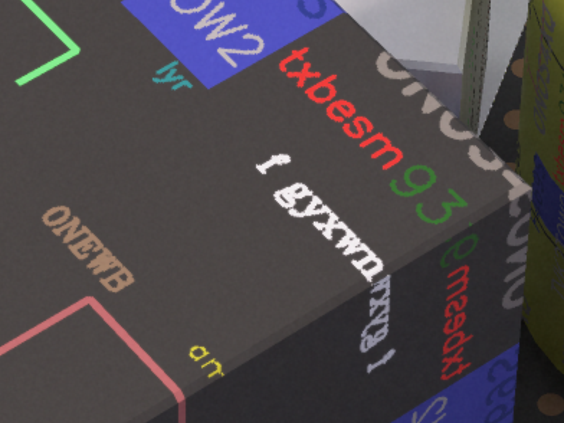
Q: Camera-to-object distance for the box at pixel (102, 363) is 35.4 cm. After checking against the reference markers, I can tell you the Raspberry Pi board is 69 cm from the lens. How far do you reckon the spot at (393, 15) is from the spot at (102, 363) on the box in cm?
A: Around 9.6 cm.
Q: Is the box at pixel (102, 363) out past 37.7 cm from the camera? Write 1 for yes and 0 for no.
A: 0
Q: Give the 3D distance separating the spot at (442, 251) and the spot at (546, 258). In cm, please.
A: Around 10.5 cm.
